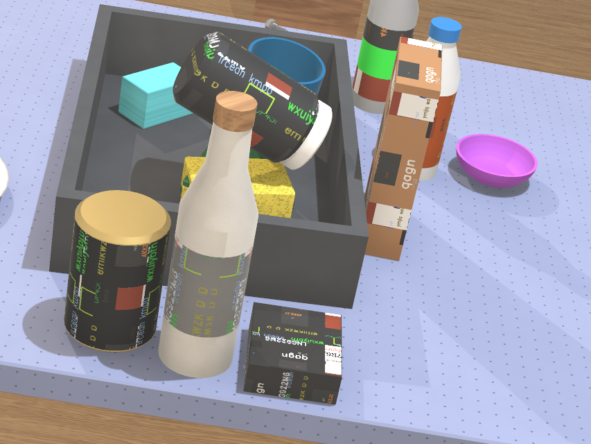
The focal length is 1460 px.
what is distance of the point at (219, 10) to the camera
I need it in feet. Looks like 11.5 ft.
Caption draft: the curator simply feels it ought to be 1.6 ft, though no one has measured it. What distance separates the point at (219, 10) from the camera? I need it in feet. Roughly 11.5 ft from the viewpoint.
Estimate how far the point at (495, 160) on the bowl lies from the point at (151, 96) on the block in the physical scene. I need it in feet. Straight line: 1.2 ft.
